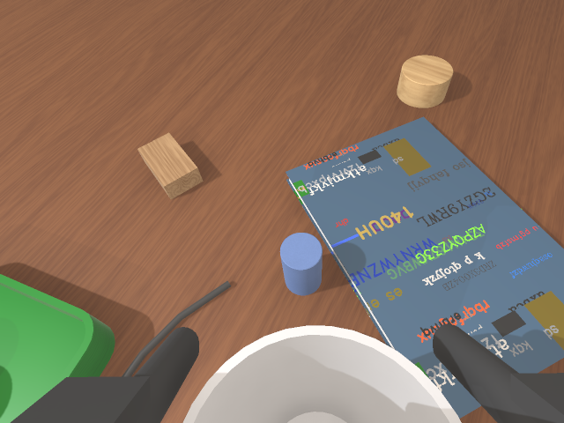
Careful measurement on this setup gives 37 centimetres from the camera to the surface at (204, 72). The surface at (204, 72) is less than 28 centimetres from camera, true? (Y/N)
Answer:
N
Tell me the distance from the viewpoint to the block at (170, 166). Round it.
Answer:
about 28 centimetres
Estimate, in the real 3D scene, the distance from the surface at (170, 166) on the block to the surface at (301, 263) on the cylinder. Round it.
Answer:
about 14 centimetres
